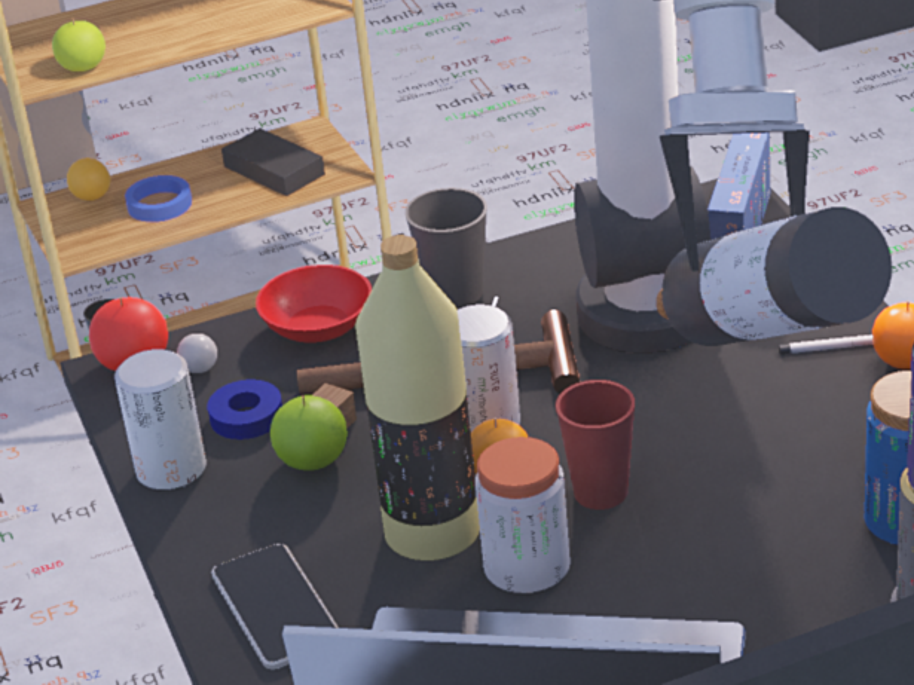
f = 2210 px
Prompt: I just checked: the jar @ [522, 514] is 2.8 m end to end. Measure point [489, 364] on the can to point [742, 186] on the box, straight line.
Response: 0.4 m

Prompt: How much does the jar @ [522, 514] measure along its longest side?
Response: It looks closer to 0.14 m, so I'd double-check that 2.8 m.

